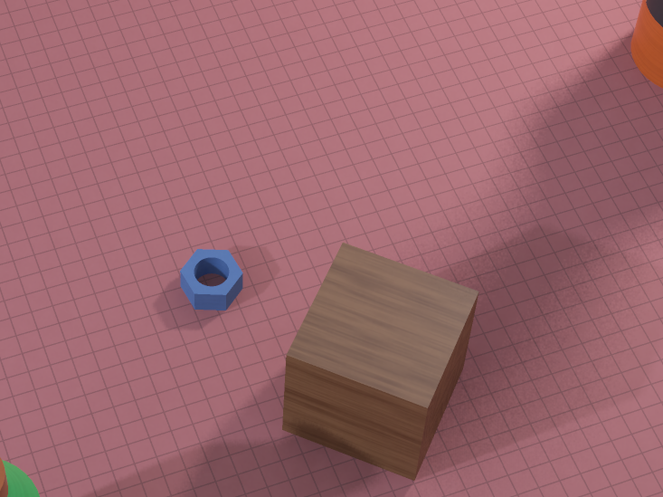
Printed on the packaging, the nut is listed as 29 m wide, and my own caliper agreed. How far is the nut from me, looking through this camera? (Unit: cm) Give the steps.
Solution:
29 m can't be right, so I'll go by the picture.
True span ≈ 2.9 cm
Edges: (180, 279), (242, 279)
Span in the image = 242 - 180 = 62 px
Focal length ≈ 1830 px
Depth = focal length · true span / span in the image = 1830 · 2.9 / 62 = 85.6 cm
